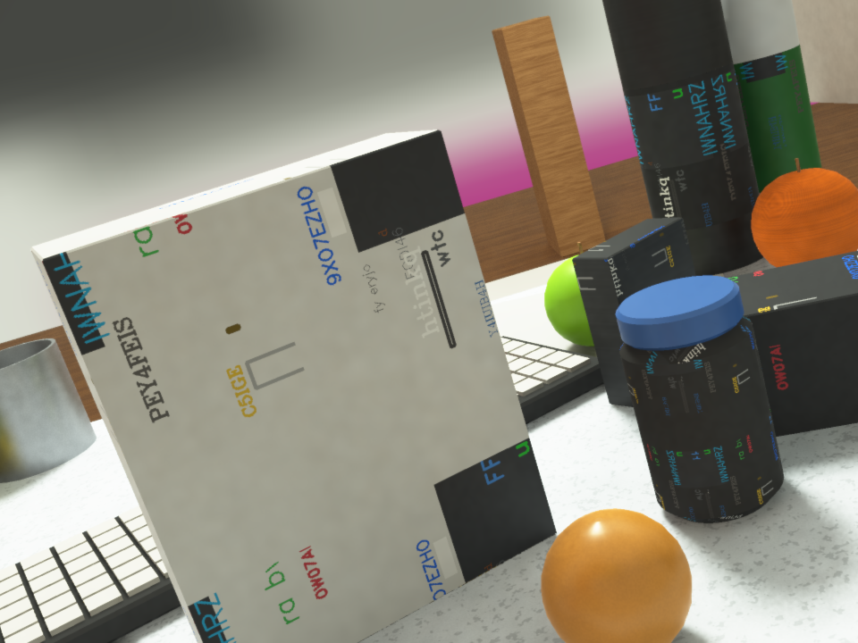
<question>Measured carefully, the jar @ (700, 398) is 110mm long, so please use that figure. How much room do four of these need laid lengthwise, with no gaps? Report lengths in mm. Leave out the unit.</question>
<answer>440</answer>
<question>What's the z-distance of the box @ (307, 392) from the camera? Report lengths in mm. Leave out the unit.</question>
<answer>413</answer>
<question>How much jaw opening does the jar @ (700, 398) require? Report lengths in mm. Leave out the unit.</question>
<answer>58</answer>
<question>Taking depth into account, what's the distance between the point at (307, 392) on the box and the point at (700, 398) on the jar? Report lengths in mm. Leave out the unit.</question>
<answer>165</answer>
